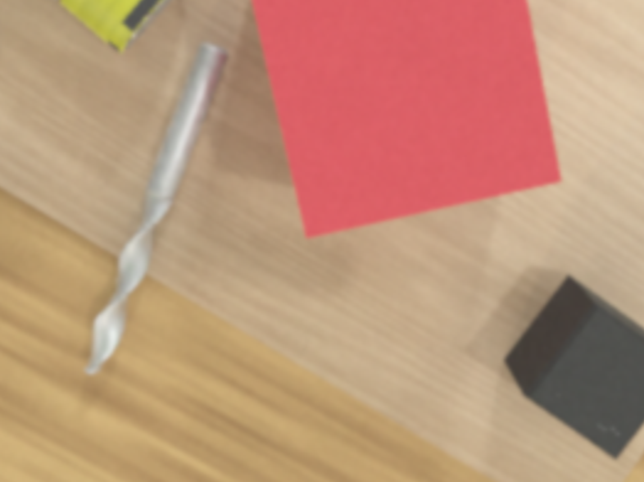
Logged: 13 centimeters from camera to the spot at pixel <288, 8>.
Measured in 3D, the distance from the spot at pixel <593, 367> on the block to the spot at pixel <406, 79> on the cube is 5 centimeters.
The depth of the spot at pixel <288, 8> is 13 centimeters.
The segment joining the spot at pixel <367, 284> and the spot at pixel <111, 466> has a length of 4.7 centimeters.
